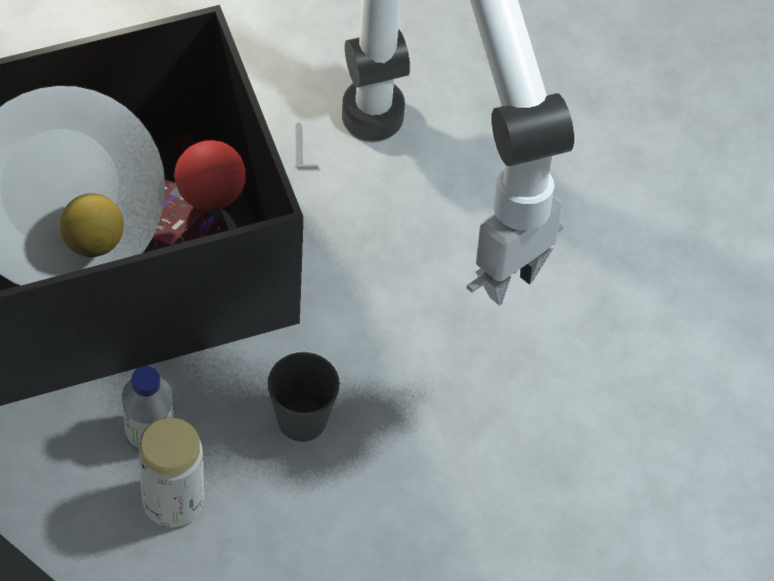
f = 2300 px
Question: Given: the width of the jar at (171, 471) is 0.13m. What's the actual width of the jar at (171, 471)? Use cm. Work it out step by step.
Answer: Actual size = 13.0 cm (as stated)
There's nothing to calculate: the width is 13.0 cm.
